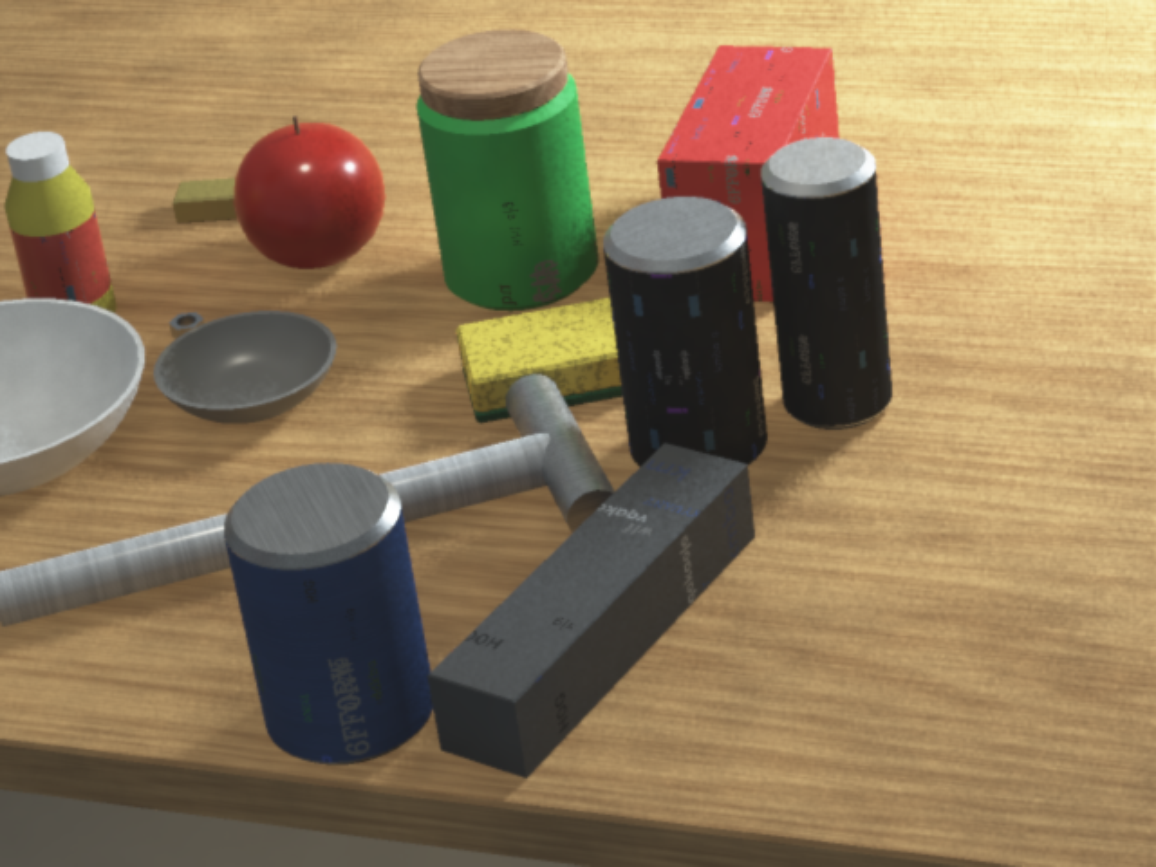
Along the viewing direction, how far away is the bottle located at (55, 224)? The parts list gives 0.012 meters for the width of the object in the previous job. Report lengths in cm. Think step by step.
Physical span ≈ 4.5 cm
Opposite edges: (11, 237), (96, 217)
Span in the image = √((96 − 11)² + (237 − 217)²) = 87 px
Focal length ≈ 3130 px
Distance from the camera = focal length × physical span ÷ span in the image = 3130 × 4.5 ÷ 87 = 161.9 cm
